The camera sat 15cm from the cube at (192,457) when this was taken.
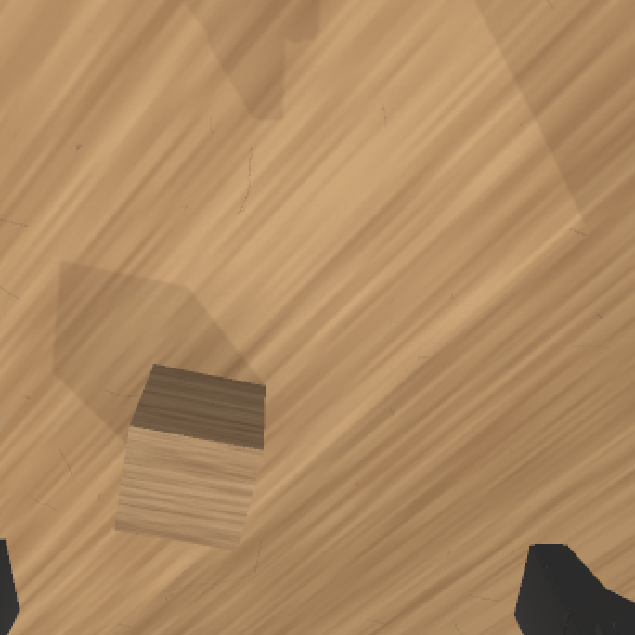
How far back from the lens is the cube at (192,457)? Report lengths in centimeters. 15
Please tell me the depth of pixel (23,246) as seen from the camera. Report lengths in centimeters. 16
